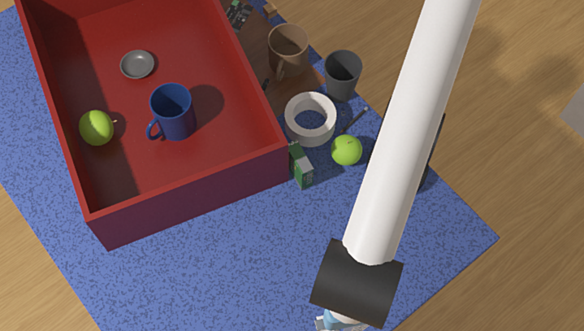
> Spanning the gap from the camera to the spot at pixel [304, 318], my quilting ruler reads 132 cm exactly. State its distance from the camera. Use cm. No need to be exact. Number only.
132
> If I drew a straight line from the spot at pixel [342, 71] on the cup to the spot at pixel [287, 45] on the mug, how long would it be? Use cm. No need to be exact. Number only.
16
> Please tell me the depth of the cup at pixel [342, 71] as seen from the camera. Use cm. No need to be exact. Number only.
152
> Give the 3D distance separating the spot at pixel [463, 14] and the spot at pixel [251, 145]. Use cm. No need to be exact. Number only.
65
